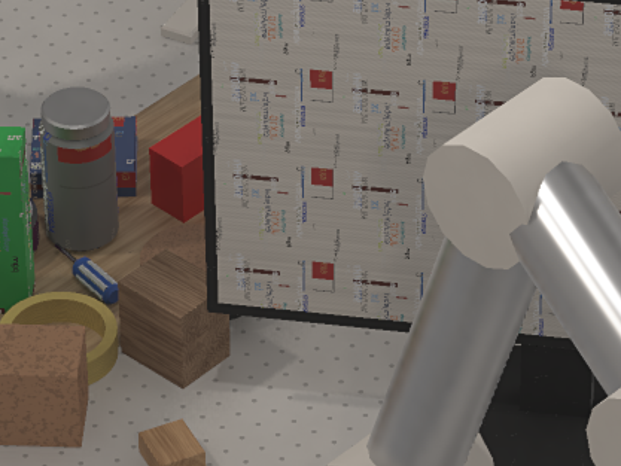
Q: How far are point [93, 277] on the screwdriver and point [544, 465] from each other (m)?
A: 0.4 metres
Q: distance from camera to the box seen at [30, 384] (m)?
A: 3.1 metres
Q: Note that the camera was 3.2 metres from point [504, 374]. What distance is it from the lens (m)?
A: 3.2 metres
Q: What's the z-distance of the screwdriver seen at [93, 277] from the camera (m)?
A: 3.3 metres
